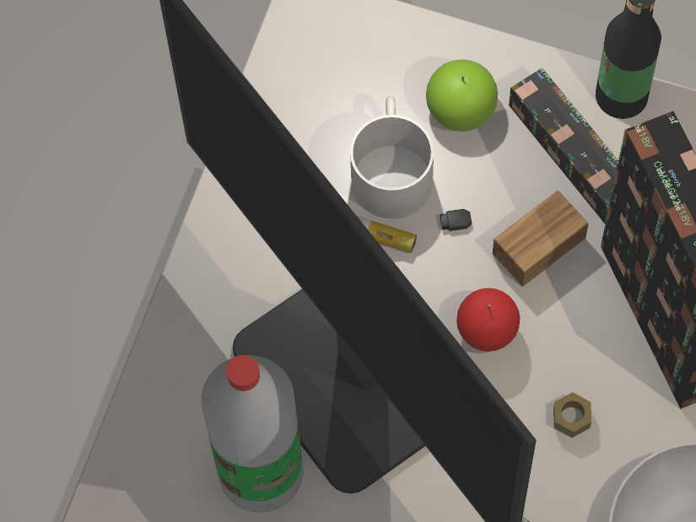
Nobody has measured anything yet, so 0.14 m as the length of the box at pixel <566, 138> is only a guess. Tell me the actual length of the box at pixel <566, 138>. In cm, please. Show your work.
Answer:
Distance from the camera ≈ 253.3 cm
Edges: (521, 81), (611, 192)
Span in the image = sqrt((611 - 521)^2 + (192 - 81)^2) = 143 px
Focal length ≈ 2310 px
True span = distance from the camera * span in the image / focal length = 253.3 * 143 / 2310 = 15.7 cm
